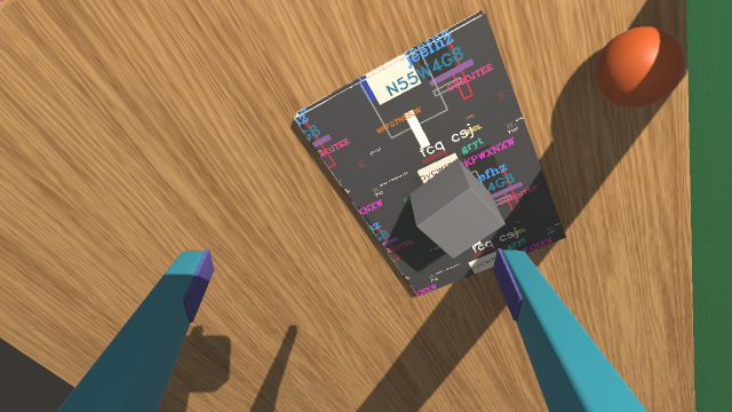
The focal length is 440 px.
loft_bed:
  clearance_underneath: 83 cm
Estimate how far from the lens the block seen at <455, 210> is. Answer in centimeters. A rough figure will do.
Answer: 26 cm
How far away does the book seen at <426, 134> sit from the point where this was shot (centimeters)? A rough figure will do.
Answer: 27 cm
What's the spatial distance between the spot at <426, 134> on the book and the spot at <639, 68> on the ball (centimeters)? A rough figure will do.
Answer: 12 cm
